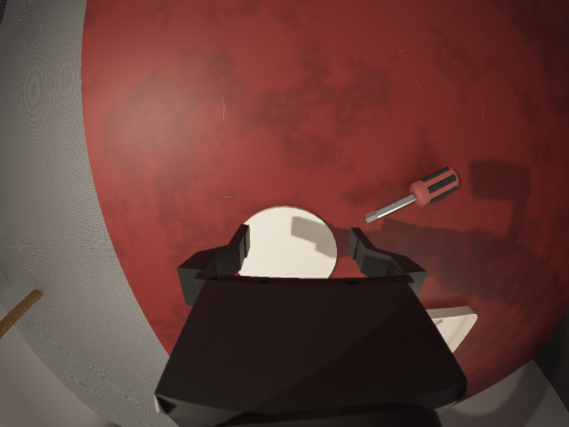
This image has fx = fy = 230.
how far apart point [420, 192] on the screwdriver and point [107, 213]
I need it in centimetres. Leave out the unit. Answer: 29
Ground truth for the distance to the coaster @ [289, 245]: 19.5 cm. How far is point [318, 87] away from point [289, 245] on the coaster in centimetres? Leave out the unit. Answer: 12.8
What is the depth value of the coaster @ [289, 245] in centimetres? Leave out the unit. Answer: 19.5
